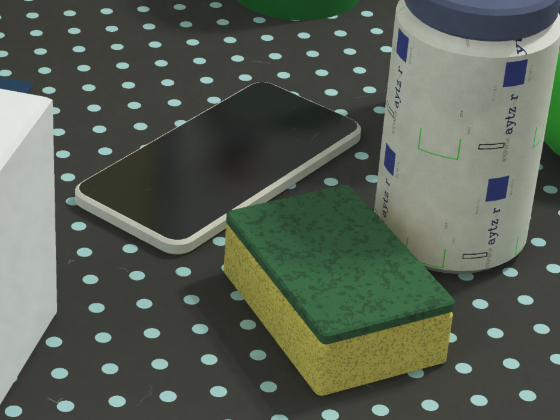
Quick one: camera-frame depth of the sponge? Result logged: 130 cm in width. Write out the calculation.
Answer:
130 cm can't be right, so I'll go by the picture.
Actual span: about 7.0 cm
Edge pixels: (271, 335), (399, 239)
Apparent span = sqrt((399 - 271)^2 + (335 - 239)^2) = 160 px
Focal length: about 1720 px
Depth = focal length * actual span / apparent span = 1720 * 7.0 / 160 = 75.2 cm
